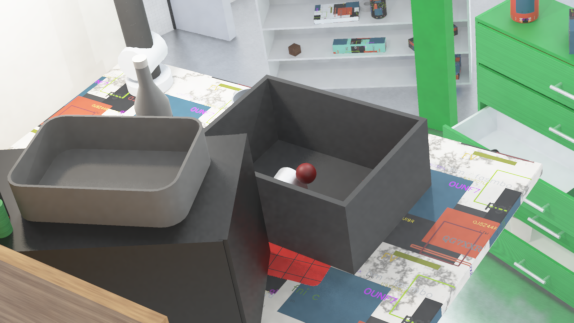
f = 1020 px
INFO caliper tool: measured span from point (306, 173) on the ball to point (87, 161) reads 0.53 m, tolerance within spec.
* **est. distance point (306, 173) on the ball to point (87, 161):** 0.53 m.
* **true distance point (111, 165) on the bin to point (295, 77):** 2.91 m.
